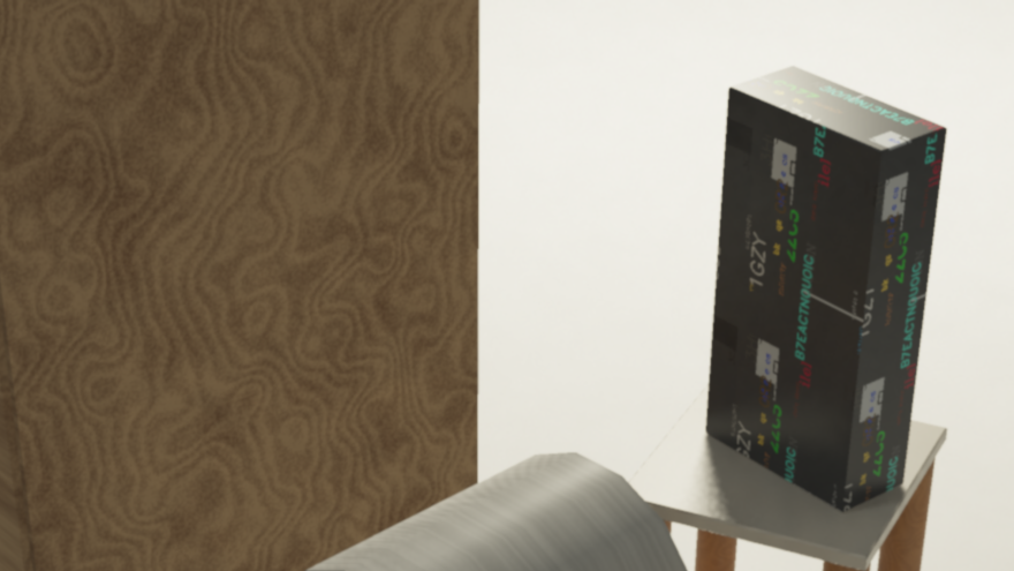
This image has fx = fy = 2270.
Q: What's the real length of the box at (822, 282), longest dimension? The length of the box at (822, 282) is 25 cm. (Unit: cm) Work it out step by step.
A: Real size = 25.0 cm (as stated)
No estimate is needed, so the answer is 25.0 cm.
